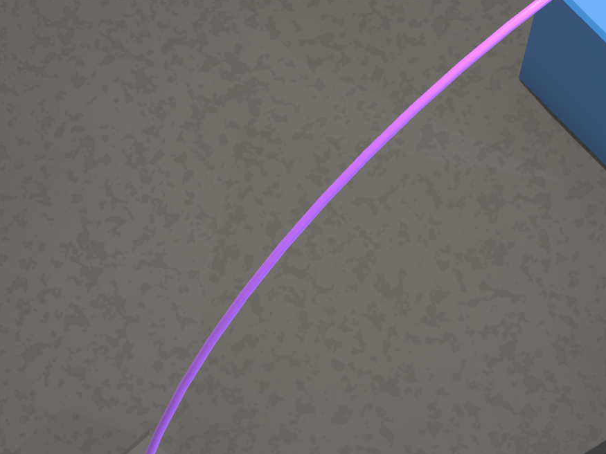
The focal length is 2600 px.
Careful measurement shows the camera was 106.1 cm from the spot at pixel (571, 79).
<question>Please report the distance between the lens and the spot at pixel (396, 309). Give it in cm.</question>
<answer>108.6 cm.</answer>
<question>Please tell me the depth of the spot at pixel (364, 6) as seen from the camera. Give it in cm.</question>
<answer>112.5 cm.</answer>
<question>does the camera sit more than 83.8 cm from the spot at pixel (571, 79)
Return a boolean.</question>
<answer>True</answer>
